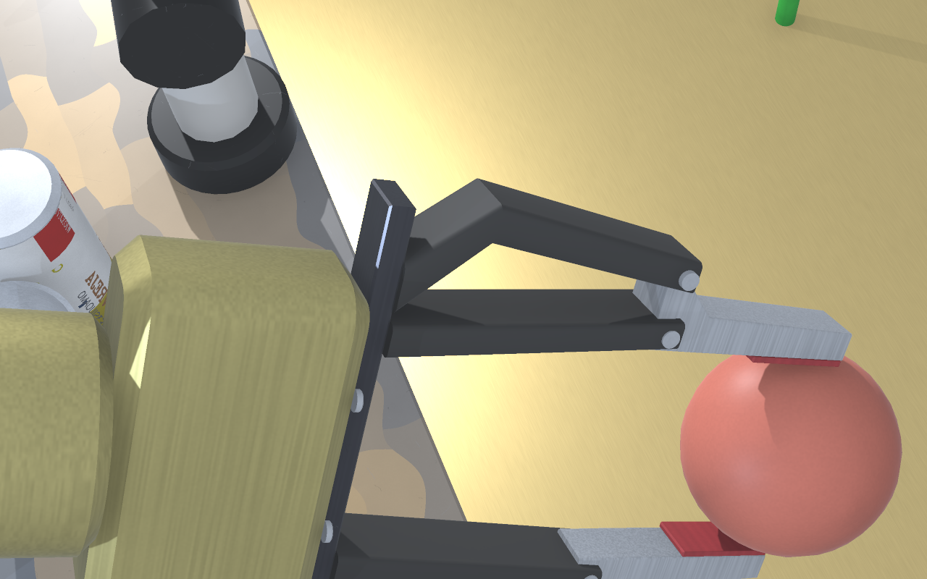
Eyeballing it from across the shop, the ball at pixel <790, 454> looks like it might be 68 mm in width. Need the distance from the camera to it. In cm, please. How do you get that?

Real span ≈ 5.5 cm
Opposite edges: (680, 454), (901, 457)
Apparent span = √((901 - 680)² + (457 - 454)²) = 221 px
Focal length ≈ 1300 px
Depth = focal length · real span / apparent span = 1300 · 5.5 / 221 = 32.4 cm
